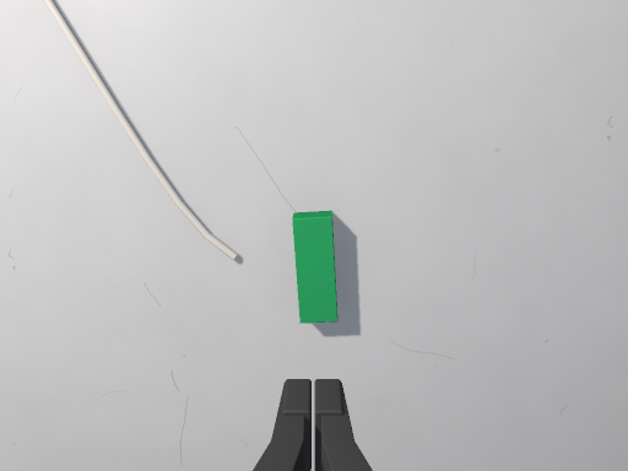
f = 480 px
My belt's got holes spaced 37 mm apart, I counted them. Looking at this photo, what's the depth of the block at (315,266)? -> 302 mm
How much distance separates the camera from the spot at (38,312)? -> 333 mm
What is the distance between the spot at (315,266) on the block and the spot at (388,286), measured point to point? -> 55 mm
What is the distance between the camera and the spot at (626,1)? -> 278 mm
